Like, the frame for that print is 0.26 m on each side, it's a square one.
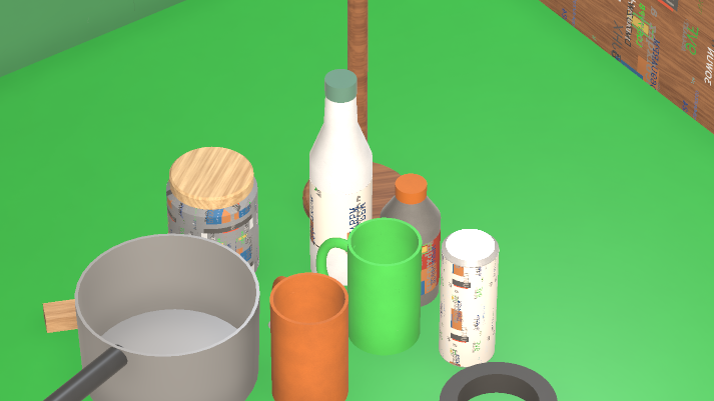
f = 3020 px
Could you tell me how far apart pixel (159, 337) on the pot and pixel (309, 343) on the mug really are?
approx. 0.2 m

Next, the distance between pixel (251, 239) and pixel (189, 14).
approx. 0.44 m

